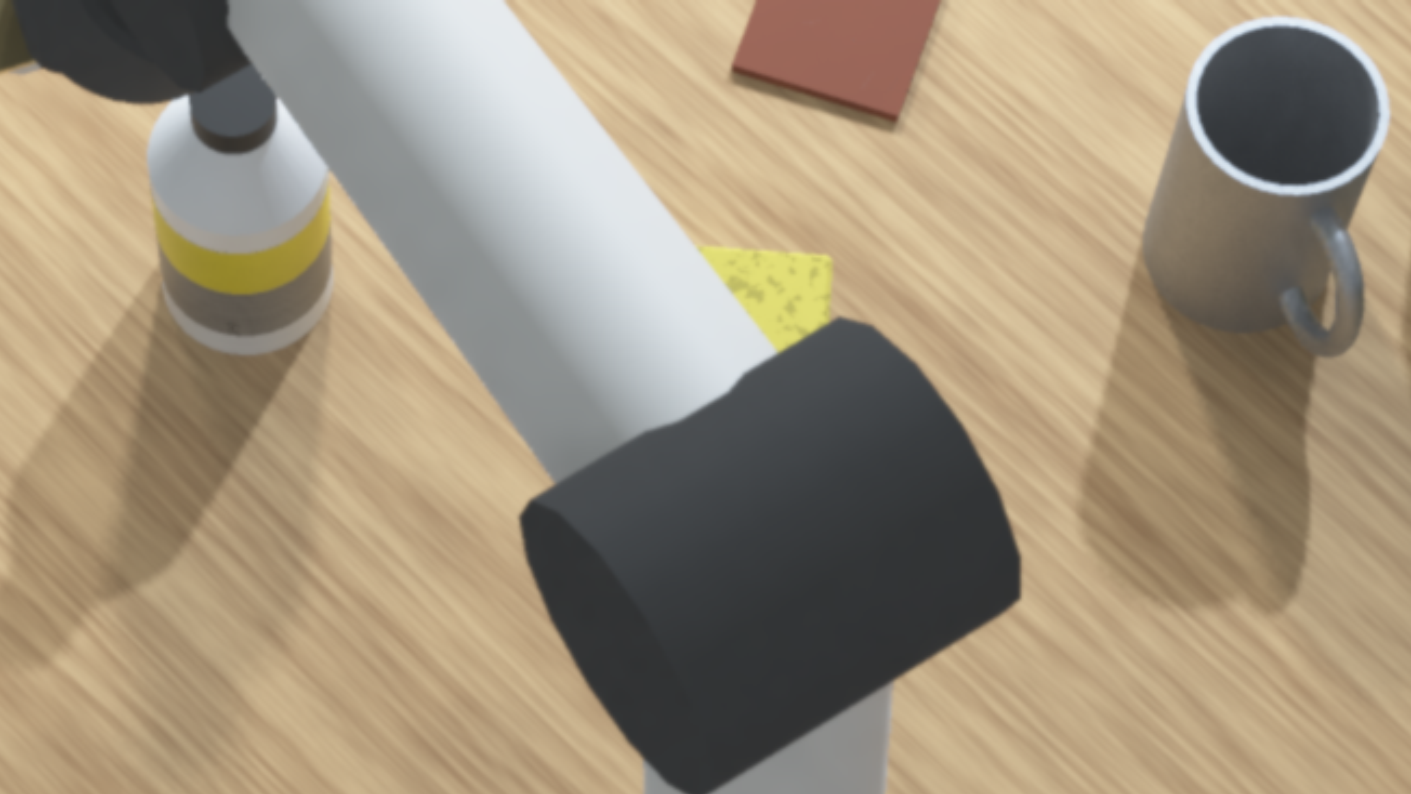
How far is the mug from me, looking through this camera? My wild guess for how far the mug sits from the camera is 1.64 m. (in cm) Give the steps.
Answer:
True size ≈ 11.9 cm
Edges: (1237, 332), (1318, 24)
Apparent size = √((1318 - 1237)² + (332 - 24)²) = 318 px
Focal length ≈ 4470 px
Distance from the camera = focal length × true size / apparent size = 4470 × 11.9 / 318 = 167.3 cm
